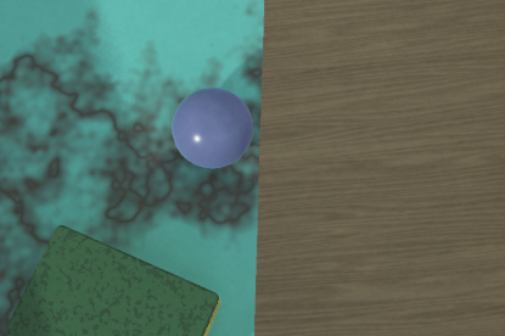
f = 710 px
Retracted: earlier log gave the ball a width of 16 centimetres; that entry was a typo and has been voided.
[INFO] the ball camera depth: 35 centimetres
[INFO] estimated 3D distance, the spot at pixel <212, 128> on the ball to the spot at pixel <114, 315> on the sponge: 10 centimetres
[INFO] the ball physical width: 4 centimetres
